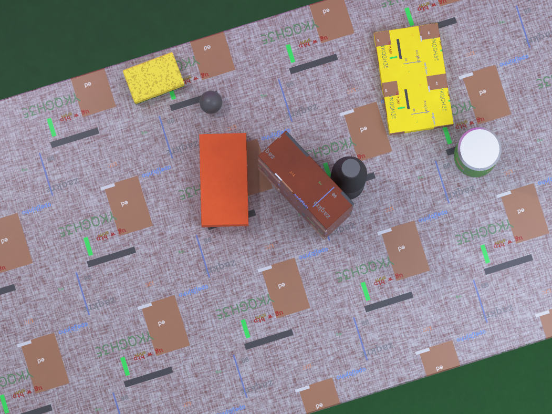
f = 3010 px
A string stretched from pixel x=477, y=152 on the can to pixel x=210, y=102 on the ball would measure 0.5 m.
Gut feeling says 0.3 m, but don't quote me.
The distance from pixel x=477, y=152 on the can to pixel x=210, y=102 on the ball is 0.5 m.
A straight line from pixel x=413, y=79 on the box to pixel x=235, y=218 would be 0.4 m long.
